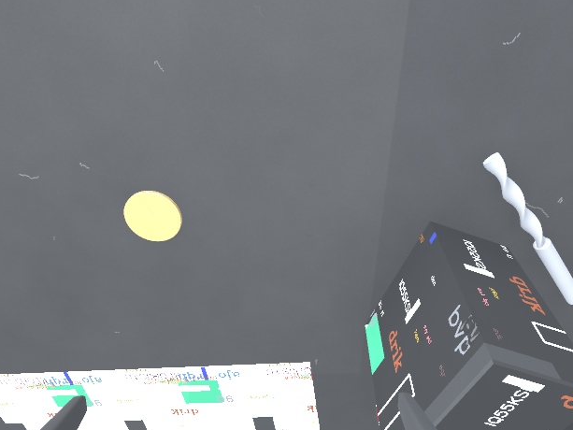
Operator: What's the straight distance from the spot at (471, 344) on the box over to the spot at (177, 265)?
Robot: 133mm
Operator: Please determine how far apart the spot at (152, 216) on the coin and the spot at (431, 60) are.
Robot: 130mm
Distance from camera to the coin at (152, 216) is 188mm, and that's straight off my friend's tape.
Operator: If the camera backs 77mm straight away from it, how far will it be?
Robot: 265mm
